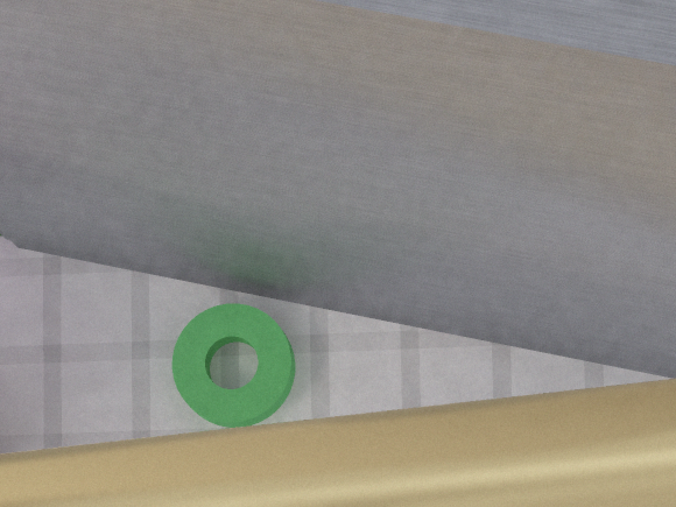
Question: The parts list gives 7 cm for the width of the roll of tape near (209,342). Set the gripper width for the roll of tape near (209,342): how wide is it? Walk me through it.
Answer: True span = 7.0 cm (from the question)
Answer: 7.0 cm
